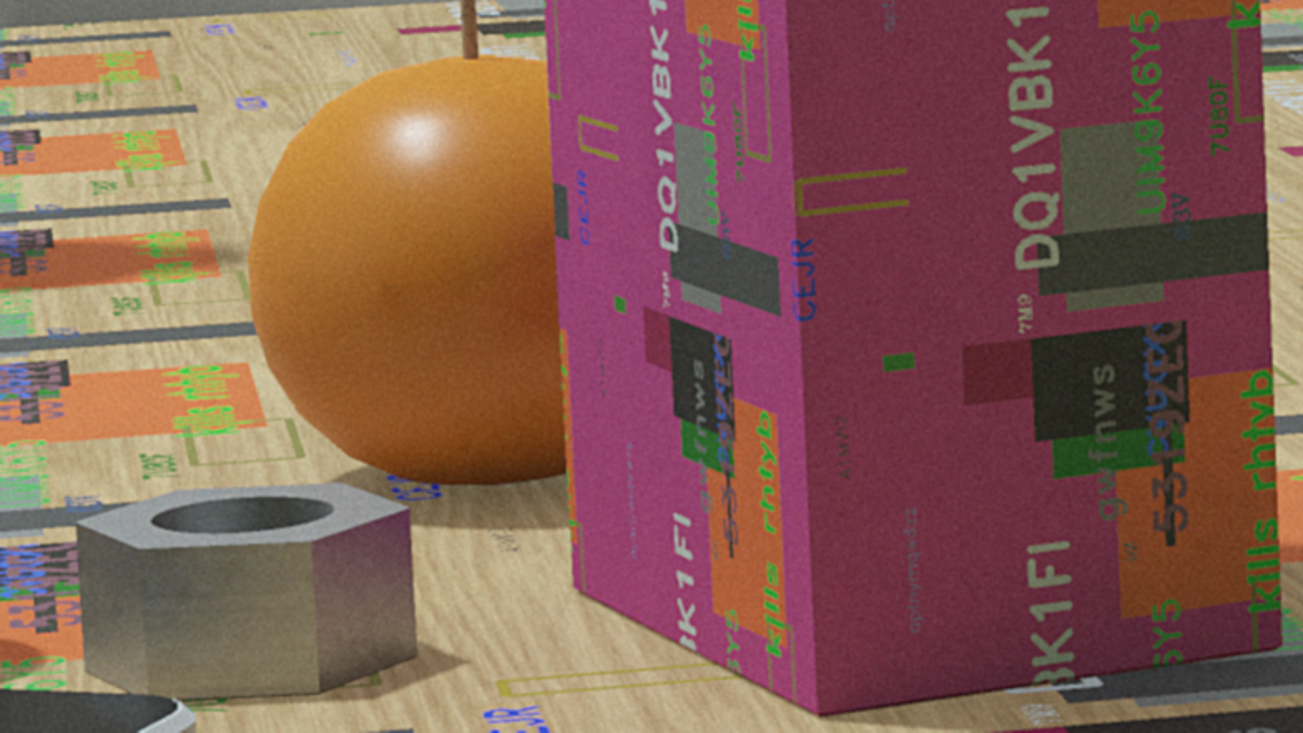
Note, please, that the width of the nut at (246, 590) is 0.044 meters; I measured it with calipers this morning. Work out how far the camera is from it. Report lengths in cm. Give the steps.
True size = 4.4 cm (as stated)
Endpoints: (80, 599), (412, 585)
Size in the image = √((412 − 80)² + (599 − 585)²) = 332 px
Focal length ≈ 5630 px
Depth = focal length × true size ÷ size in the image = 5630 × 4.4 ÷ 332 = 74.6 cm
